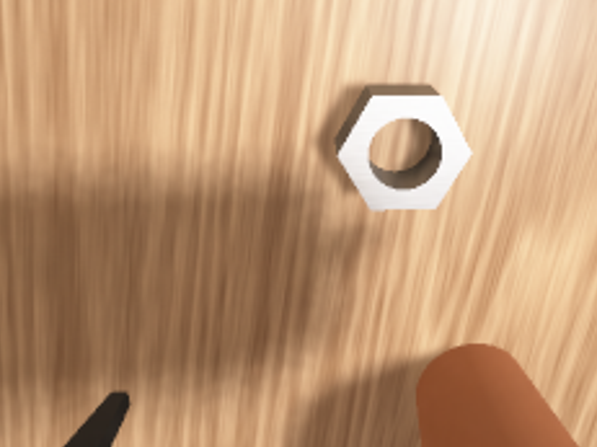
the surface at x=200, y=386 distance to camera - 26.7 cm.
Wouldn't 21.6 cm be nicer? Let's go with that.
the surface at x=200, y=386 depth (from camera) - 26.7 cm.
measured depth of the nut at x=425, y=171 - 22 cm.
